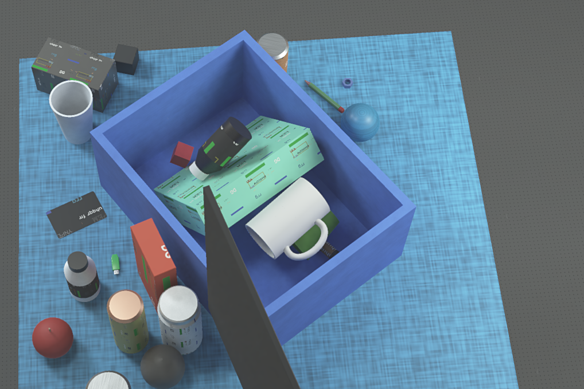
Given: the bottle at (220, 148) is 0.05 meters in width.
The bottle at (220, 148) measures 0.05 meters across.
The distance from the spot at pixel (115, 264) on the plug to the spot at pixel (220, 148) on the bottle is 0.28 meters.
